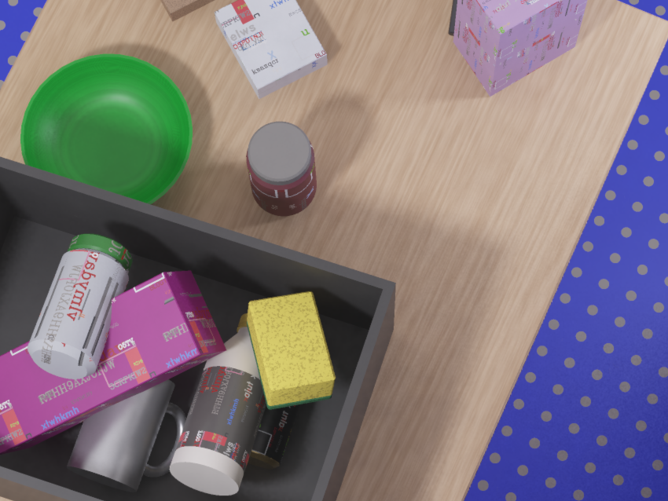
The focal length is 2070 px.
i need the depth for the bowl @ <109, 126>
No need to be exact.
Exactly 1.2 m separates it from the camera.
That's 1.2 m.
